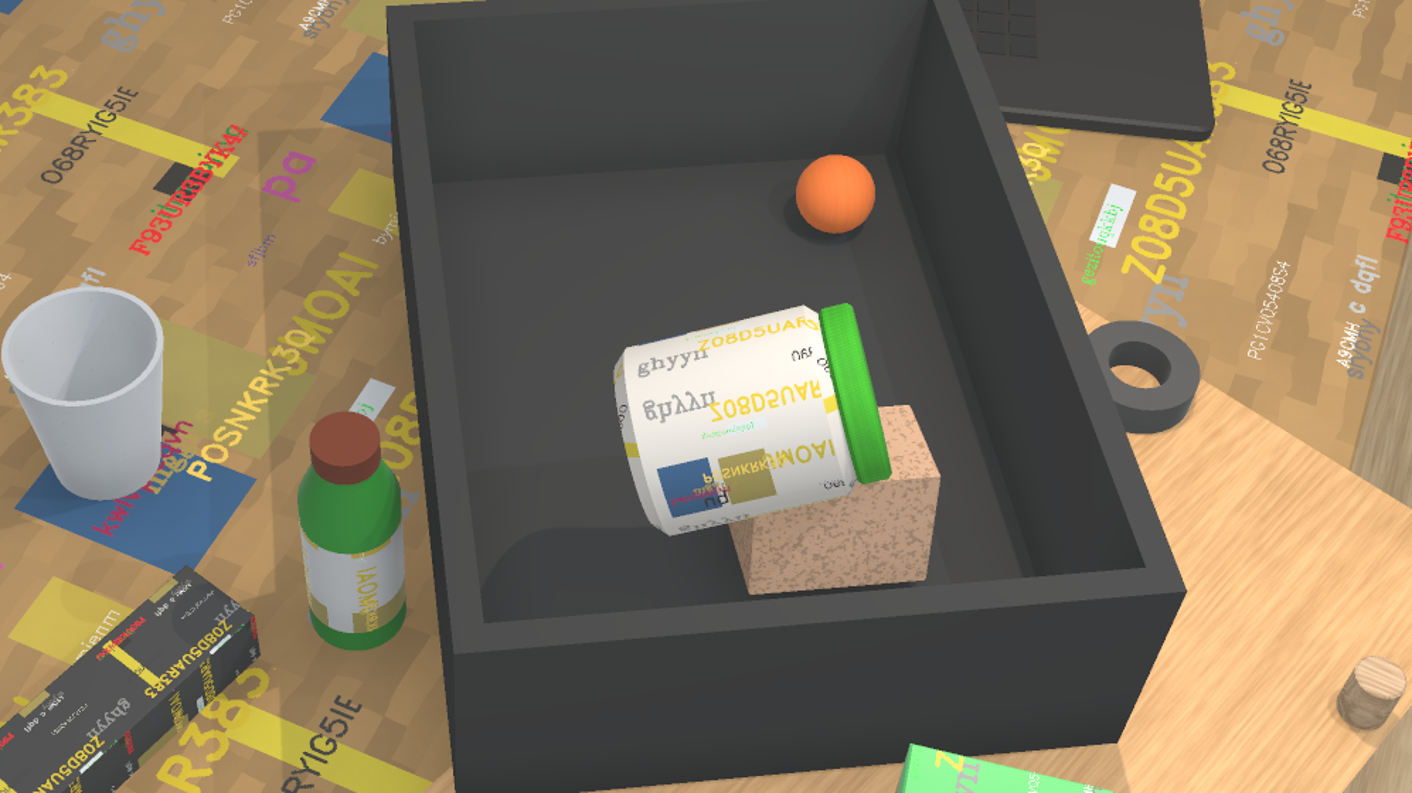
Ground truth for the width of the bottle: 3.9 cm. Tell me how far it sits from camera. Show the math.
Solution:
Physical size ~ 3.9 cm (from the question)
Opposite edges: (301, 535), (401, 527)
Size in pixels = sqrt((401 - 301)**2 + (535 - 527)**2) = 100 px
Focal length ~ 2050 px
Depth = focal length * physical size / size in pixels = 2050 * 3.9 / 100 = 80.0 cm
